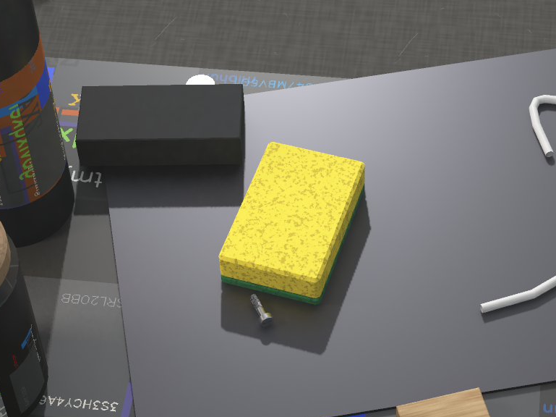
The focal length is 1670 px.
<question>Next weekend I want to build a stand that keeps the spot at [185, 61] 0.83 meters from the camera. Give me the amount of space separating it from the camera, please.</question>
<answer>2.392 meters</answer>
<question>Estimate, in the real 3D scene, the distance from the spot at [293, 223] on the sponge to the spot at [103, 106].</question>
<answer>0.162 meters</answer>
